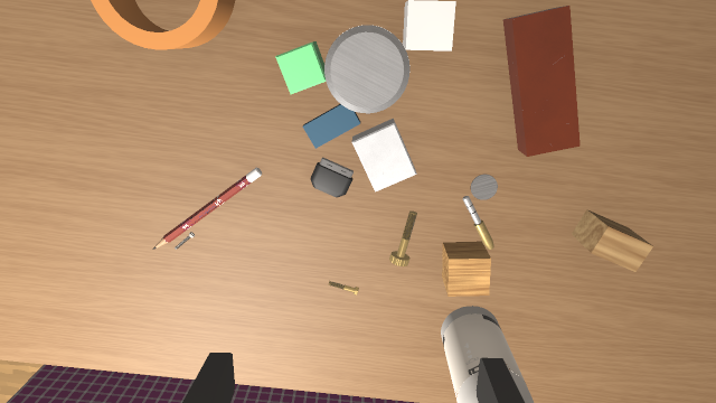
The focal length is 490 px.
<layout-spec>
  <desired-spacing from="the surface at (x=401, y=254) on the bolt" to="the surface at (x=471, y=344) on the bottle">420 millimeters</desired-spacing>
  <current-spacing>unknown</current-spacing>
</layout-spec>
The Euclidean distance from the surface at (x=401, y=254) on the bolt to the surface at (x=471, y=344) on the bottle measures 104 millimeters.
